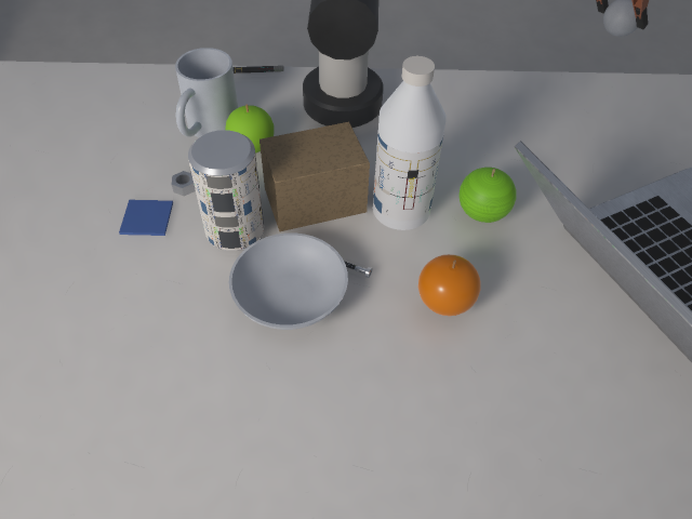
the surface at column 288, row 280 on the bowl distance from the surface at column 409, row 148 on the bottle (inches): 7.4
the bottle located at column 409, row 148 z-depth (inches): 25.7
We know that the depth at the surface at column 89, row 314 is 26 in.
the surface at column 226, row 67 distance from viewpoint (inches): 31.8
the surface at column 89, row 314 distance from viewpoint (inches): 26
